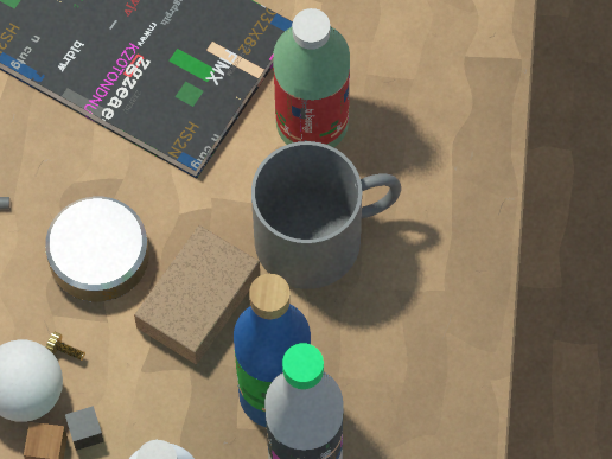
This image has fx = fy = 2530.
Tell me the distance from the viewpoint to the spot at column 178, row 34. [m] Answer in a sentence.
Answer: The scene depth at the spot at column 178, row 34 is 2.19 m.
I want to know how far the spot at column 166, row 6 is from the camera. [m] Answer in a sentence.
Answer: The camera is separated from the spot at column 166, row 6 by 2.2 m.
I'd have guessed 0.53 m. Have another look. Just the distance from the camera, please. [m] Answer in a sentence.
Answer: The camera is separated from the spot at column 166, row 6 by 2.2 m.
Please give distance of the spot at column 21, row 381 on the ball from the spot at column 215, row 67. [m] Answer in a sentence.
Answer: The straight-line distance between the spot at column 21, row 381 on the ball and the spot at column 215, row 67 is 0.34 m.
